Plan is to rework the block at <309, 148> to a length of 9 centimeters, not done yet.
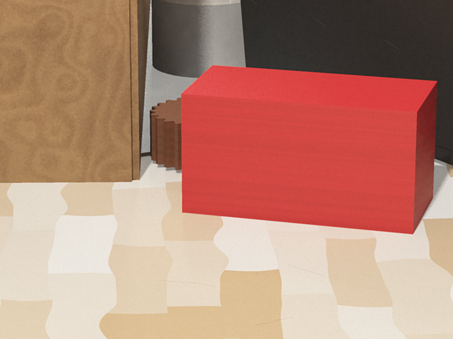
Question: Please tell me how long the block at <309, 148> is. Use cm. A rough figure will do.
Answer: 11

